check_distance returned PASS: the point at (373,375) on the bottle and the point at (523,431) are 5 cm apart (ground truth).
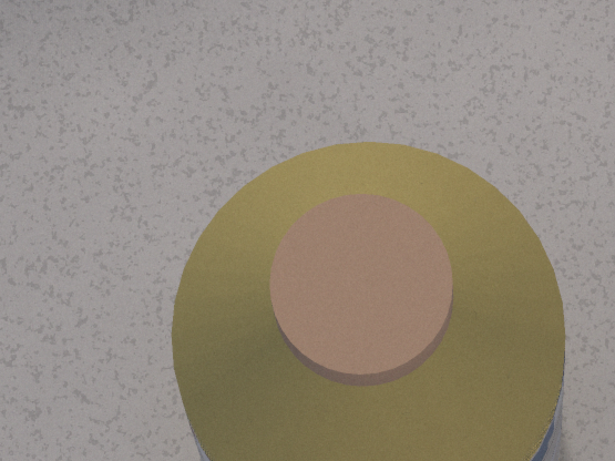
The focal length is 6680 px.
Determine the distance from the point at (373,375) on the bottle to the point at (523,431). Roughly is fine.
It's 5 cm.
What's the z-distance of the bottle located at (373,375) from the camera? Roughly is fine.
The camera is 101 cm from the bottle located at (373,375).
